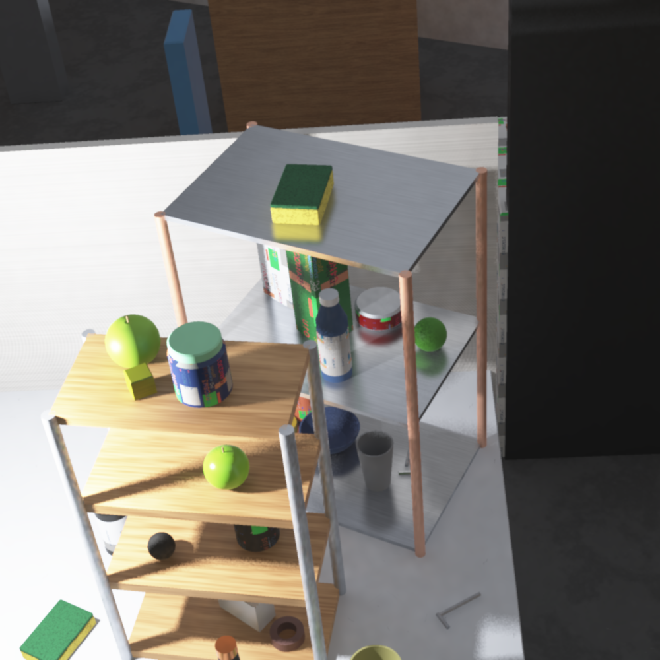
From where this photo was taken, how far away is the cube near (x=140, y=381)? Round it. 1.6m
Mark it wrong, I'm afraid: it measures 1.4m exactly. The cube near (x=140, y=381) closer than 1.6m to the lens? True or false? True
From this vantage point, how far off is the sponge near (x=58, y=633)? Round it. 1.7m
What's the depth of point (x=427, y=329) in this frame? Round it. 1.7m
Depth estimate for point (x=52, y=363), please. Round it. 2.1m
